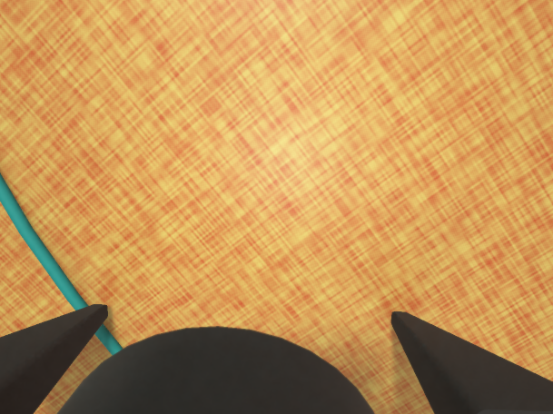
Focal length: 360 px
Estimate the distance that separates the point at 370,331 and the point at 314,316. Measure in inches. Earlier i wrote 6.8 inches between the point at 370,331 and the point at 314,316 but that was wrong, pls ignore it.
about 0.9 inches

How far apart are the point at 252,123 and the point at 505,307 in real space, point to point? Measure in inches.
about 4.3 inches

